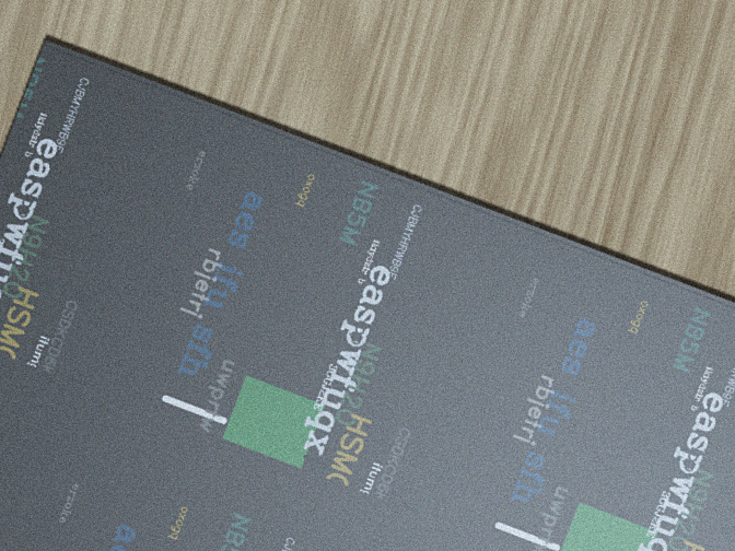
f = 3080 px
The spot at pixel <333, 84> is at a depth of 23 inches.
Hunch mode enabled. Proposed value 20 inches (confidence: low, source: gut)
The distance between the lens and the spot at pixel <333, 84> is 23 inches.
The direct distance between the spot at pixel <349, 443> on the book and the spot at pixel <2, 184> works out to 3 inches.
